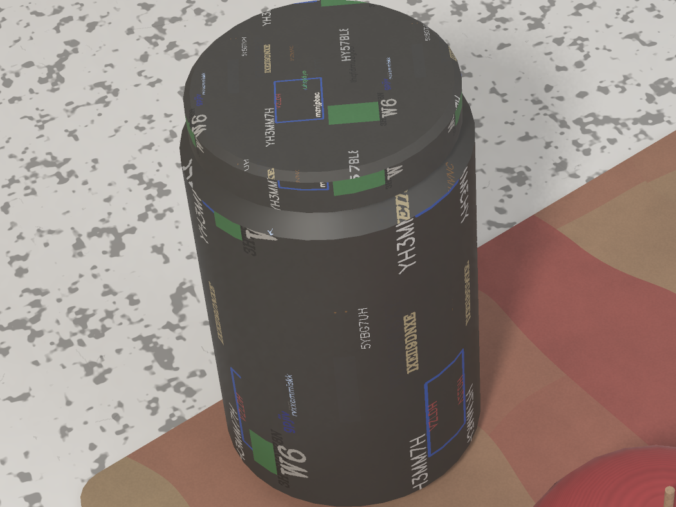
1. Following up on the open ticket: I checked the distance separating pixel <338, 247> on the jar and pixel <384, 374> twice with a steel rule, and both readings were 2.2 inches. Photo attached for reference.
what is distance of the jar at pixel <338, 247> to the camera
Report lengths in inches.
About 19.3 inches.
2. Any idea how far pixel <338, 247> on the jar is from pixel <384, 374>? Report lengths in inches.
2.2 inches.
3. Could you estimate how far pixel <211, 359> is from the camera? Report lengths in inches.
About 24.8 inches.
